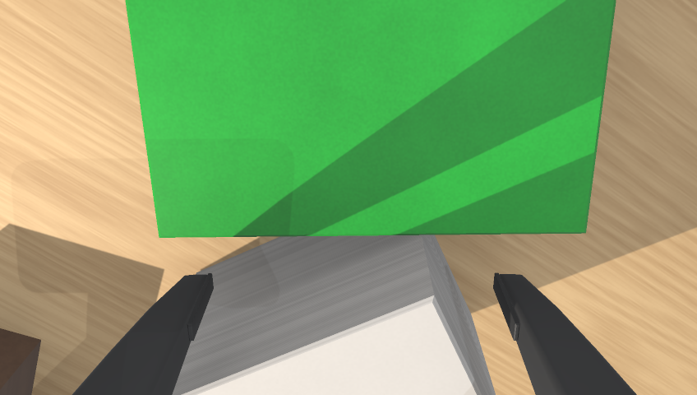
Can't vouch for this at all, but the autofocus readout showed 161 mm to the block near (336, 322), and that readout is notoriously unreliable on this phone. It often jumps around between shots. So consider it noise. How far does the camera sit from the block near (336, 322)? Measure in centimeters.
13.8 cm
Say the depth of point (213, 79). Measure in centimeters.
14.2 cm
